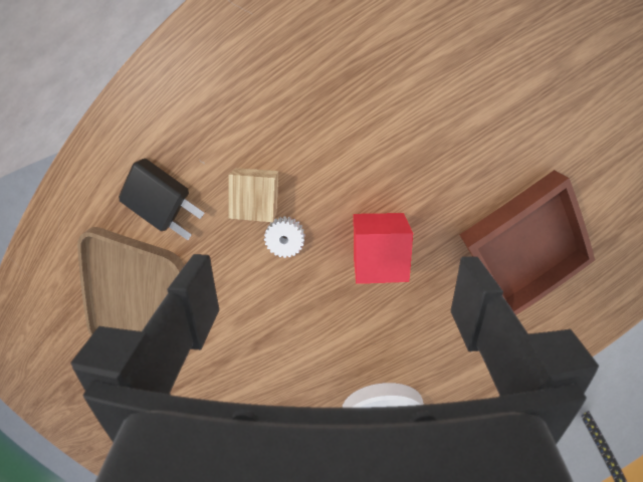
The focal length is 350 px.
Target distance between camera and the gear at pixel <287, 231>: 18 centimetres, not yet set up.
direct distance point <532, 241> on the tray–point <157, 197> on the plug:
30 centimetres.
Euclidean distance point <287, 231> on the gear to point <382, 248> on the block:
7 centimetres.
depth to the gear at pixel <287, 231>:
25 centimetres.
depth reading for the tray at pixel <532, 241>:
26 centimetres.
